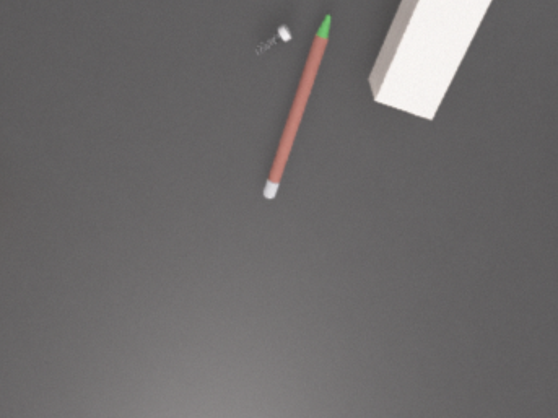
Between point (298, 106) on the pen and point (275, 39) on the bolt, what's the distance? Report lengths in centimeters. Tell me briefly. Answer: Point (298, 106) on the pen and point (275, 39) on the bolt are 4.2 cm apart.
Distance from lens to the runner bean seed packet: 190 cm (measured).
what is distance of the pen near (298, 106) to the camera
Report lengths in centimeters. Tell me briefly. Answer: The depth of the pen near (298, 106) is 38.3 cm.
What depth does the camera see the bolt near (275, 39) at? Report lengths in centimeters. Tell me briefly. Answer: The bolt near (275, 39) has a depth from the camera of 36.4 cm.
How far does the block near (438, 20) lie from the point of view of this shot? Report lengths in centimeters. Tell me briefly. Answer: The distance between the lens and the block near (438, 20) is 32.7 cm.
